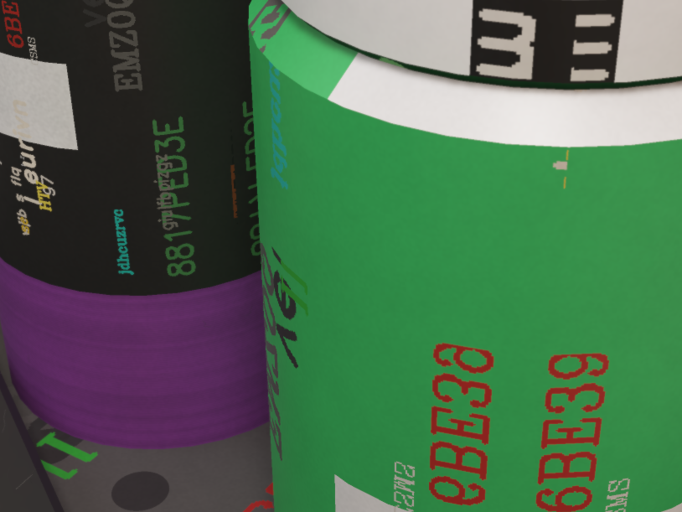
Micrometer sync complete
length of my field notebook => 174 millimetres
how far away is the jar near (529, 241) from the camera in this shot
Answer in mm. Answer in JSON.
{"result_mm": 174}
